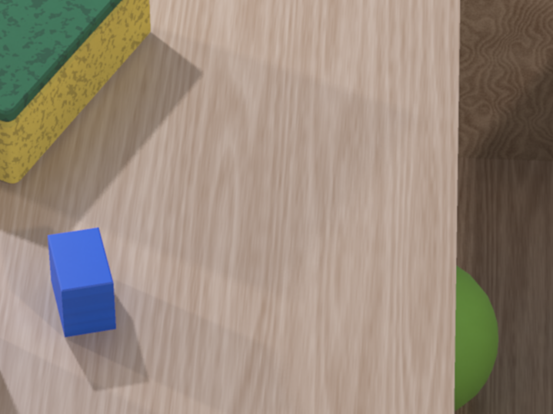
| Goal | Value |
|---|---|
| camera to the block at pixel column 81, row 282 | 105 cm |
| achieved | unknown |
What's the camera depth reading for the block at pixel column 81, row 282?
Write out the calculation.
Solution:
True span ≈ 2.2 cm
Endpoints: (52, 286), (112, 277)
Span in the image = sqrt((112 - 52)^2 + (286 - 277)^2) = 61 px
Focal length ≈ 2860 px
Depth = focal length * true span / span in the image = 2860 * 2.2 / 61 = 103.1 cm
